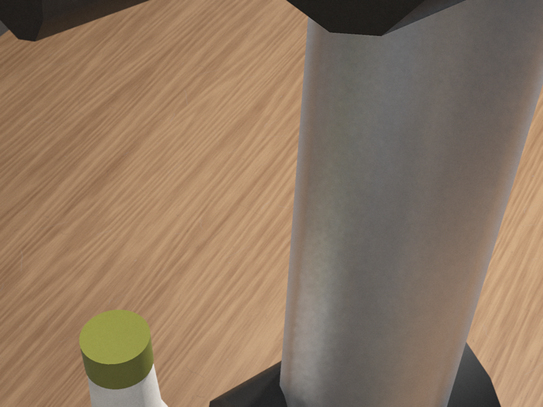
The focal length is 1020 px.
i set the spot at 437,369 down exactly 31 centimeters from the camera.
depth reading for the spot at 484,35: 21.3 centimeters
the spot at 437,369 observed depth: 31 centimeters
